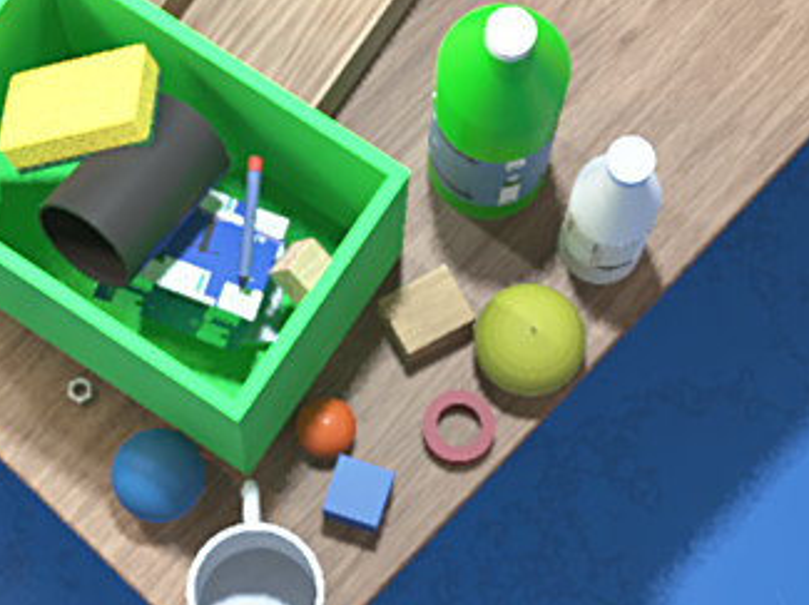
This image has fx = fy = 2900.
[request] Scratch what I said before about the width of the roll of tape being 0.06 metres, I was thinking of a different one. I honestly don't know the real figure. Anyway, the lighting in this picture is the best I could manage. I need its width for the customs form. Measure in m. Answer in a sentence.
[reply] My estimate is 0.05 metres.
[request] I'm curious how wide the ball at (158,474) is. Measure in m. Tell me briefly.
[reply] Something like 0.06 metres.
